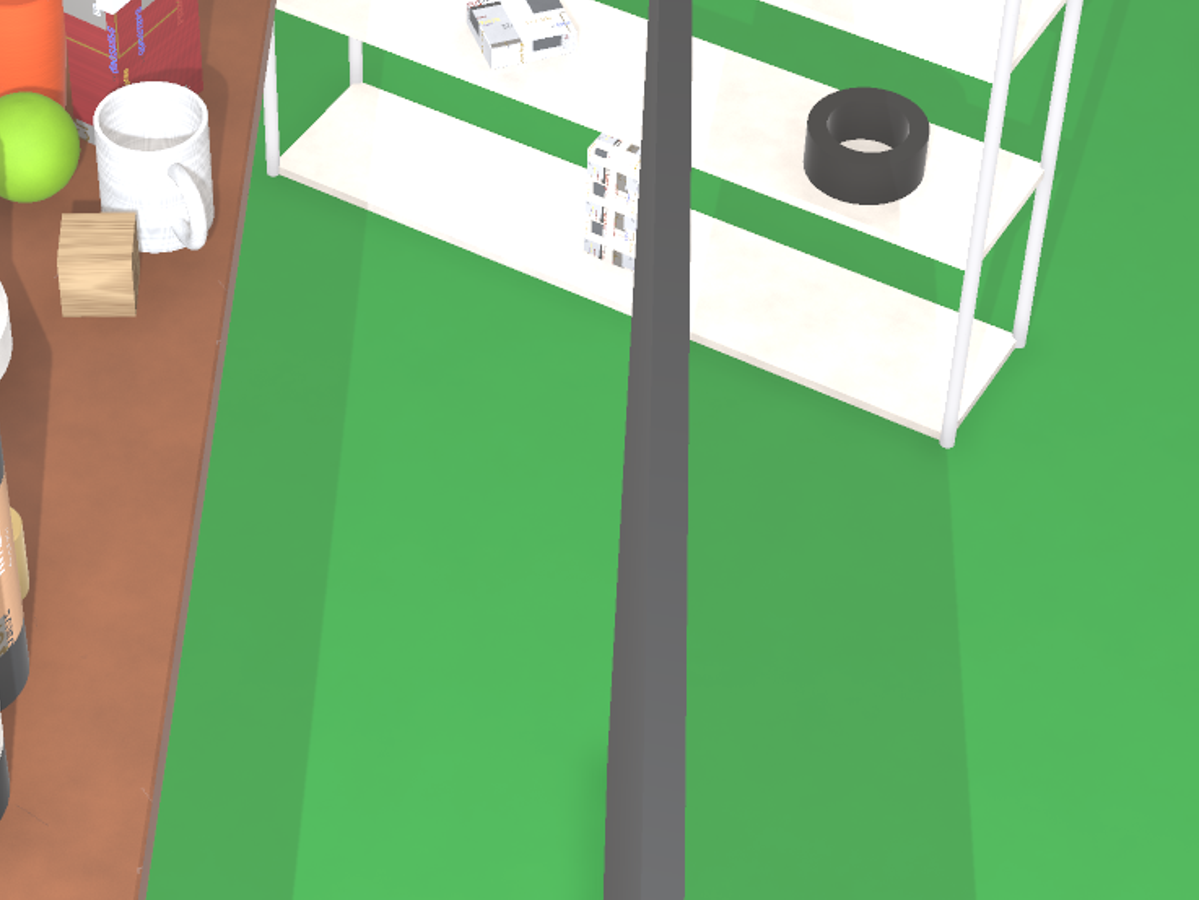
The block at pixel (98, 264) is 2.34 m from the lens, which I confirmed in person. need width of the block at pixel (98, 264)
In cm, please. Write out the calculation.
Depth = 234.0 cm (your figure)
Endpoints: (57, 265), (139, 265)
Span in pixels = 139 - 57 = 82 px
Focal length ≈ 3440 px
True span = depth × span in pixels / focal length = 234.0 × 82 / 3440 = 5.6 cm
